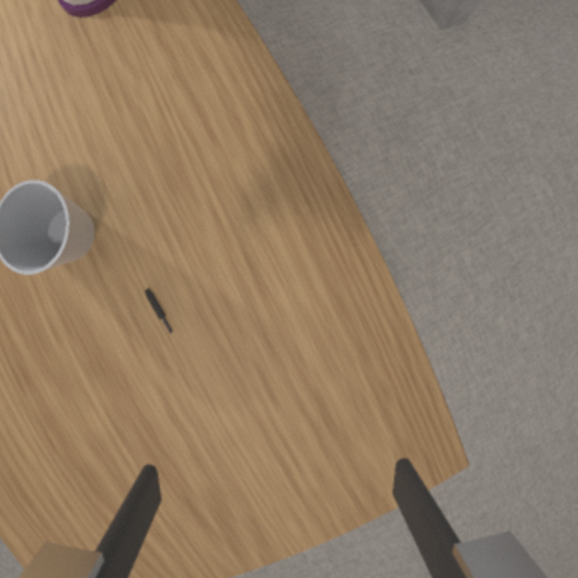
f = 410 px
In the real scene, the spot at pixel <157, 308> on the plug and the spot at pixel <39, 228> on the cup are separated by 6.3 inches, point to point.
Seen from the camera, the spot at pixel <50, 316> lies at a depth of 16.1 inches.
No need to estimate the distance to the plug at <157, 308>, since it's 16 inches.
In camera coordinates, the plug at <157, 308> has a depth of 16 inches.
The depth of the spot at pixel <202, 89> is 15.9 inches.
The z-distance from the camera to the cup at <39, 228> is 15 inches.
